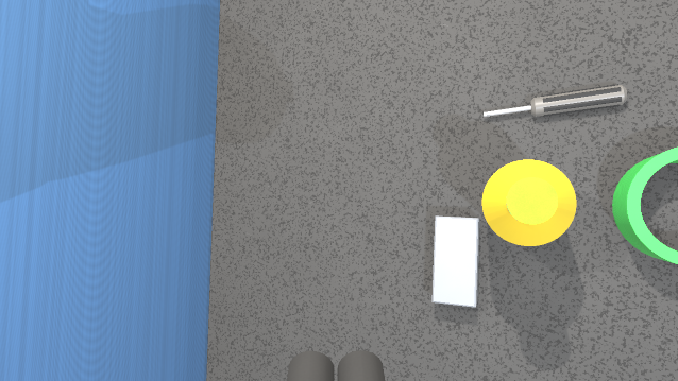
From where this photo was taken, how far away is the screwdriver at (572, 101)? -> 15.4 in
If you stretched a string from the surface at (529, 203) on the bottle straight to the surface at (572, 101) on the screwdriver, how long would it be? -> 6.7 in
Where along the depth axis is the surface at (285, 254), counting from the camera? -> 19.8 in
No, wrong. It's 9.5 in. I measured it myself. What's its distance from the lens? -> 9.5 in
